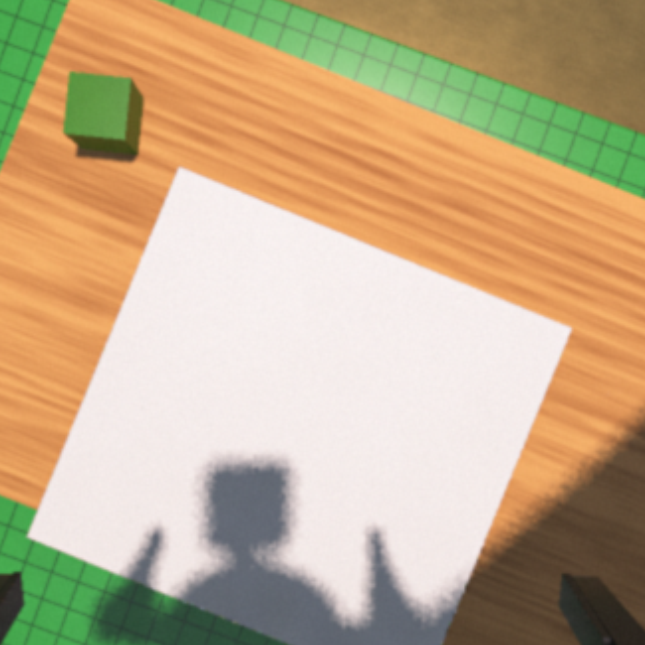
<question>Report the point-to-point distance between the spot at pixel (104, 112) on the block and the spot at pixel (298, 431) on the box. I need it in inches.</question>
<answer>7</answer>
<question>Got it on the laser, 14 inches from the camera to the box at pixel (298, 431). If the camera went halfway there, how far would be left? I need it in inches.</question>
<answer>7</answer>
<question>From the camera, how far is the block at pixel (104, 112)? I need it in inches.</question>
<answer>14</answer>
